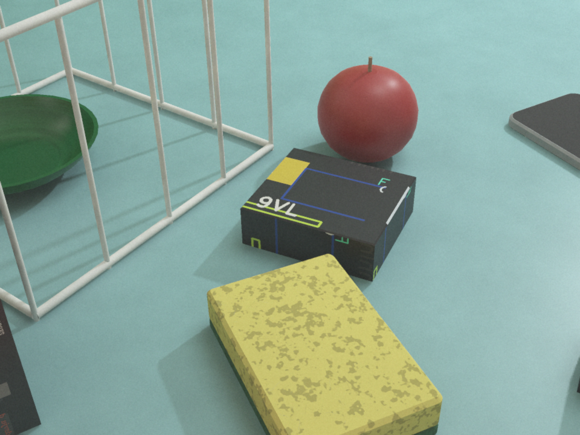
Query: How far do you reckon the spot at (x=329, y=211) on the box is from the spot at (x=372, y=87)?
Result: 101 mm
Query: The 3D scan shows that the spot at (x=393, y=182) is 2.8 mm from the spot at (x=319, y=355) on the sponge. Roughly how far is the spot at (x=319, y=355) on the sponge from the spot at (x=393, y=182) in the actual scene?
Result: 2.8 mm can't be right. It looks like about 147 mm.
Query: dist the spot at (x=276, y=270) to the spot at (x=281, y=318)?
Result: 36 mm
